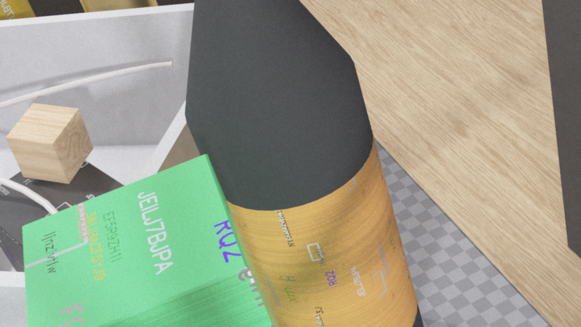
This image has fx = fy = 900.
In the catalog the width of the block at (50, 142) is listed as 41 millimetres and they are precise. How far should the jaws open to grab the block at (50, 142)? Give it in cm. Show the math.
Physical size = 4.1 cm (given)
Answer: 4.1 cm
